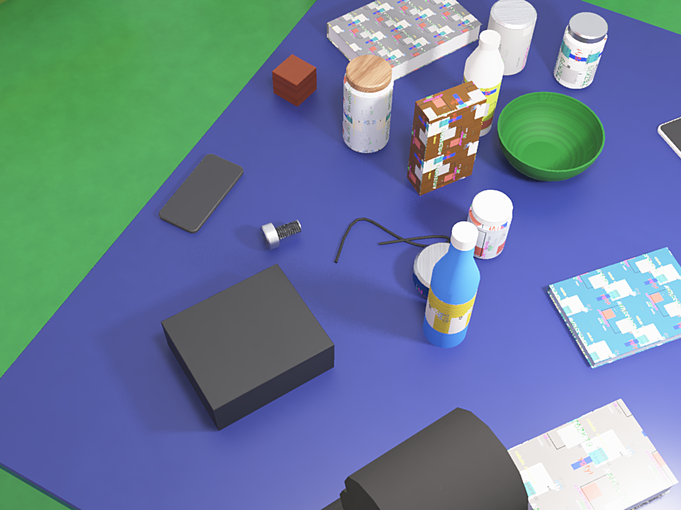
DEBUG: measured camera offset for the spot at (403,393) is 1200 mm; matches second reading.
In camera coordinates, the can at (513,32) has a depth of 1449 mm.
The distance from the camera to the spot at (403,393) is 1200 mm.
